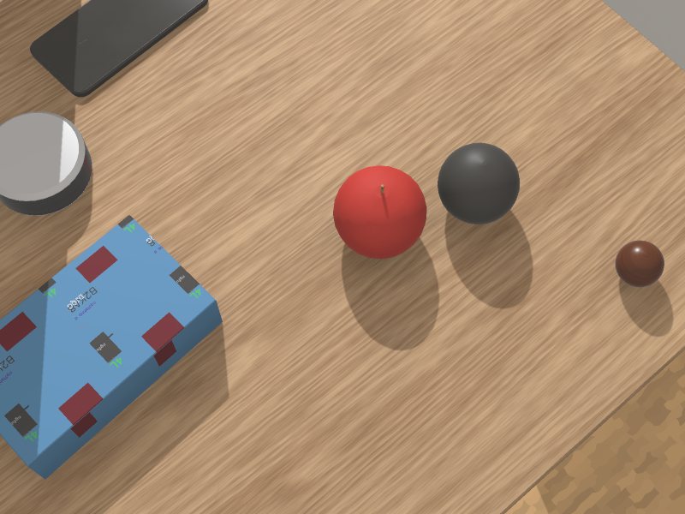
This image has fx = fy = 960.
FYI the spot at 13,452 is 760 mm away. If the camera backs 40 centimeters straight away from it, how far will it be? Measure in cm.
116 centimeters.

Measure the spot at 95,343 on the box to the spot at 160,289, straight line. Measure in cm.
6.5 centimeters.

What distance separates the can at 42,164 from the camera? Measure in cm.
82.6 centimeters.

